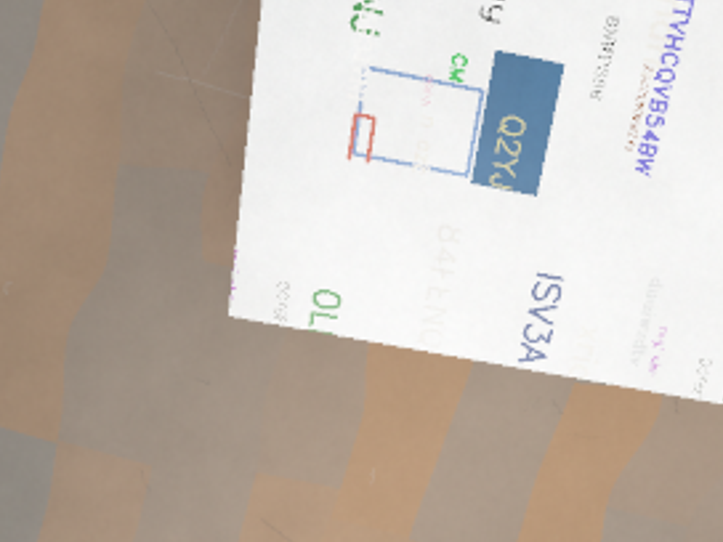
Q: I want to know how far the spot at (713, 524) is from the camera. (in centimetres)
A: about 39.6 centimetres
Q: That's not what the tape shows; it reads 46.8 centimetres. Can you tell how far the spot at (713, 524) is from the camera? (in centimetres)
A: 46.8 centimetres
